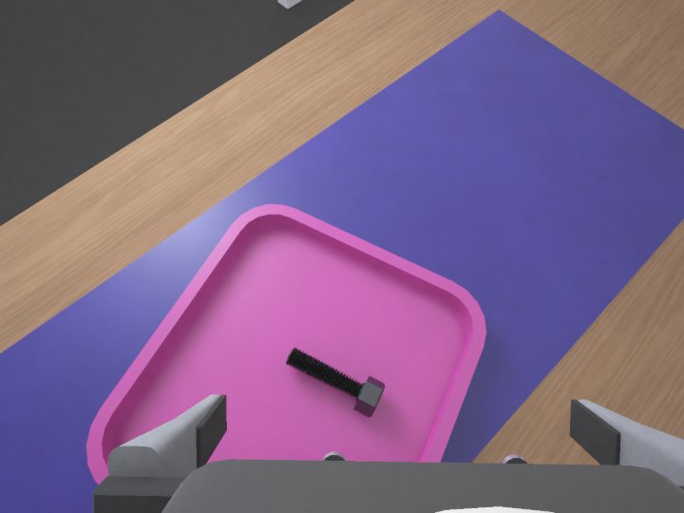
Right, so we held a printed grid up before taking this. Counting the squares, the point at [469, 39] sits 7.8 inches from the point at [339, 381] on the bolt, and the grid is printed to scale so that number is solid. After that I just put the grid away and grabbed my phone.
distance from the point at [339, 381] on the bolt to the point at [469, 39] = 7.8 inches
